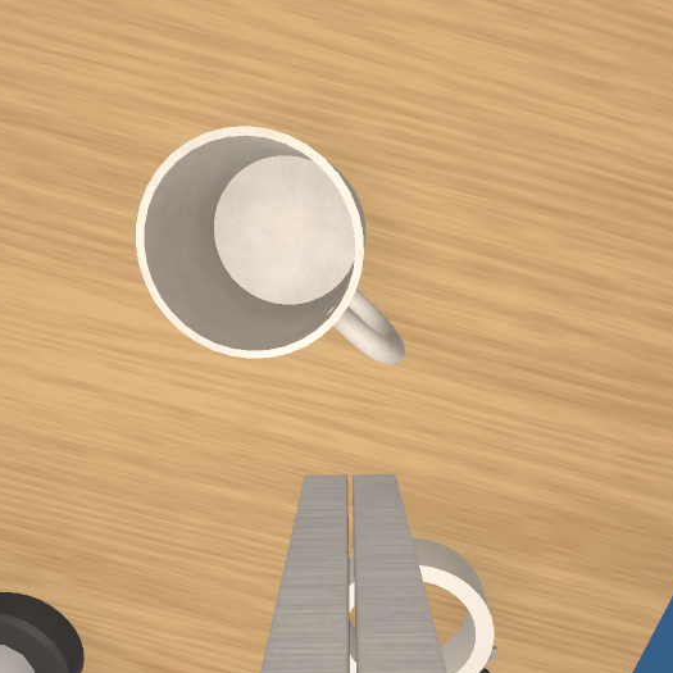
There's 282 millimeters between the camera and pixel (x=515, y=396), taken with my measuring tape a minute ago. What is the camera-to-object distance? 282 millimeters
